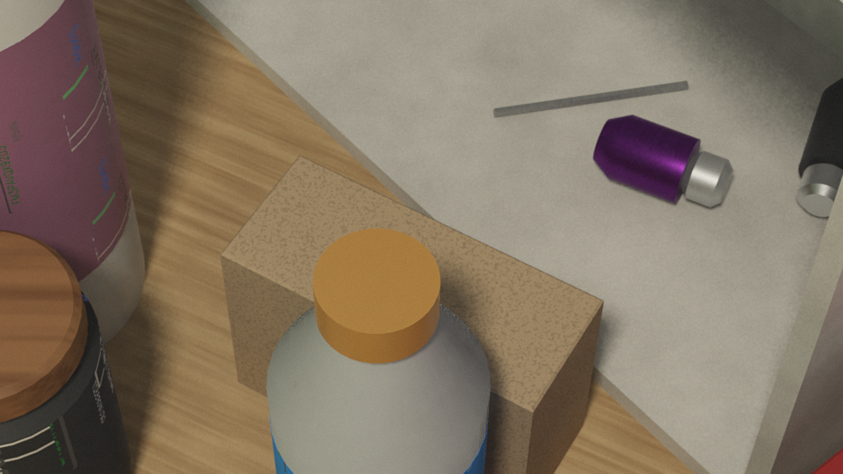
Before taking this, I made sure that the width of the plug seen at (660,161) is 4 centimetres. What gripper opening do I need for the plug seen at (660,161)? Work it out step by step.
Physical size ≈ 4.0 cm (given)
So the width is 4.0 cm.
